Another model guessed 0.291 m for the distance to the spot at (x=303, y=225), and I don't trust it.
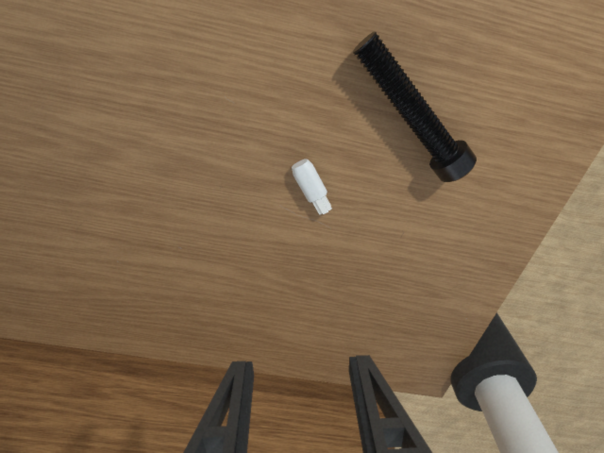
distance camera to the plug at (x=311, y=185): 0.304 m.
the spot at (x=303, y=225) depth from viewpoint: 0.339 m.
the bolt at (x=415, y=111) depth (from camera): 0.266 m.
